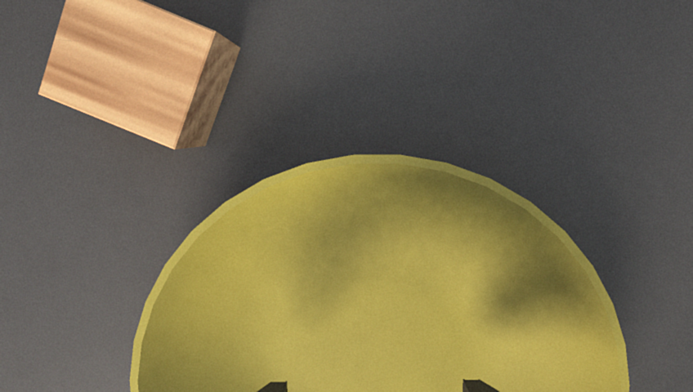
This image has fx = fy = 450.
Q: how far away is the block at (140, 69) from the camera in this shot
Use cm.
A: about 15.5 cm
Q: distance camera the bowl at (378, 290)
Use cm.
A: about 19.5 cm
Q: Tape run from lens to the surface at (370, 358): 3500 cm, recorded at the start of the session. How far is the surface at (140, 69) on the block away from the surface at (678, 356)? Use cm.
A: about 24.8 cm
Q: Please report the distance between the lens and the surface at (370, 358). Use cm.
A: I think there's been a mix-up: it looks like 20 cm, not 3500 cm.
